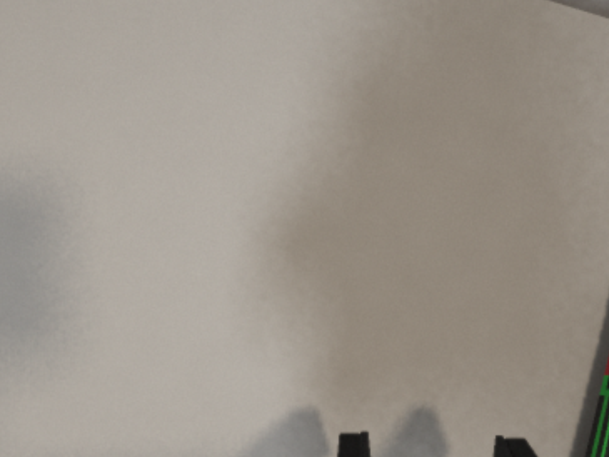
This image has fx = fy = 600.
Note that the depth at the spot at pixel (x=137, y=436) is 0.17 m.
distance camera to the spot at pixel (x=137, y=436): 0.17 m.
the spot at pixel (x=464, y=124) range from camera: 0.257 m.
